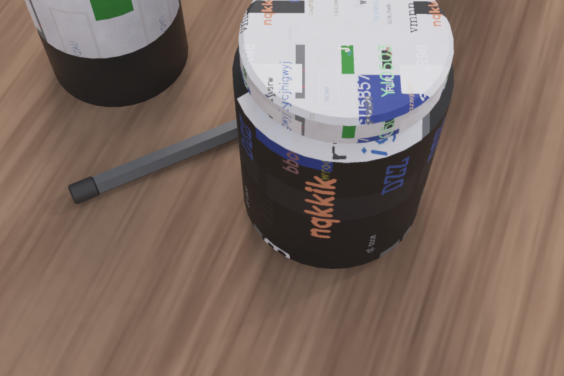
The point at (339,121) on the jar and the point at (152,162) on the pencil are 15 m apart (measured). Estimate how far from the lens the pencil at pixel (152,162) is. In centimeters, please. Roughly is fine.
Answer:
about 38 centimeters
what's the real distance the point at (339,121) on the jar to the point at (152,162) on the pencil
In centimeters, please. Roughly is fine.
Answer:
I think there's been a mix-up: it looks like 15 centimeters, not 15 m.
